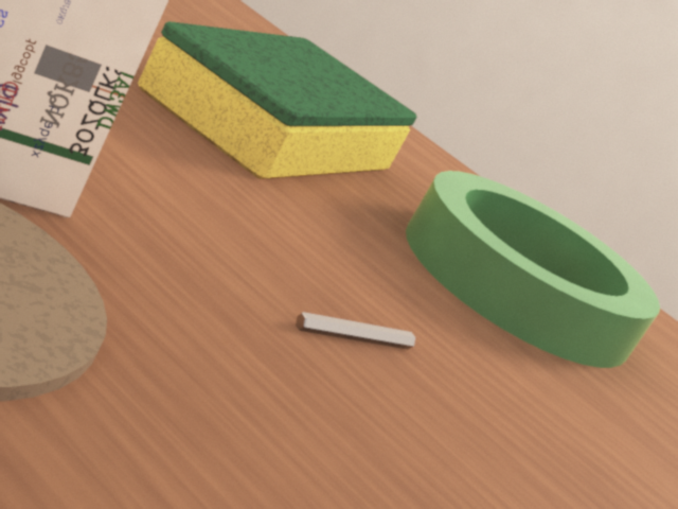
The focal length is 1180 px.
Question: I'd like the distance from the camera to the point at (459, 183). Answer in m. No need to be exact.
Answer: roughly 0.49 meters

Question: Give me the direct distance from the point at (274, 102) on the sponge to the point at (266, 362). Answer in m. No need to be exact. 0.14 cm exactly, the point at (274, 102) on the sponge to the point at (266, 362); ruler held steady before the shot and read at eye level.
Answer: That 0.14 cm doesn't fit this picture. I'd estimate 0.14 meters.

